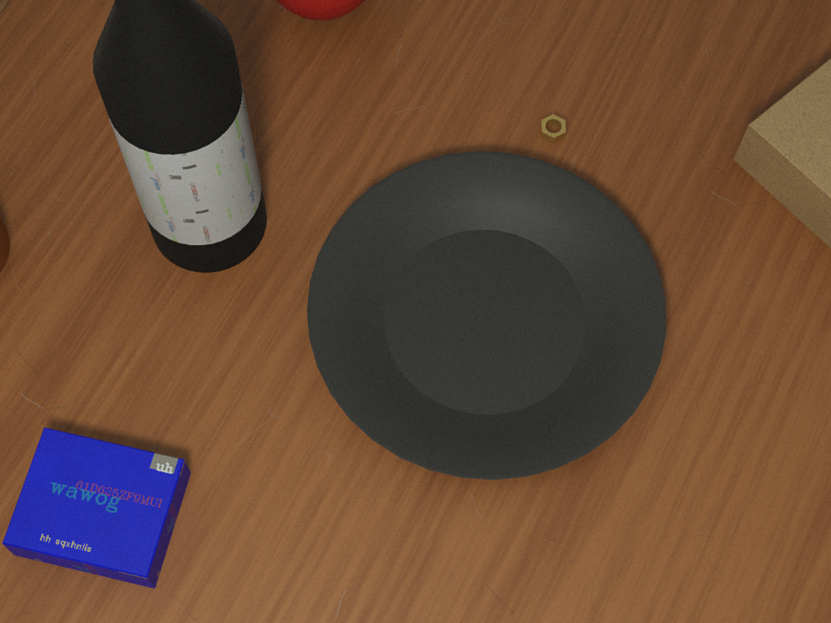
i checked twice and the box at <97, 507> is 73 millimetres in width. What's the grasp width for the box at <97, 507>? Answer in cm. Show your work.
Actual size ≈ 7.3 cm, as given
There's nothing to calculate: the width is 7.3 cm.
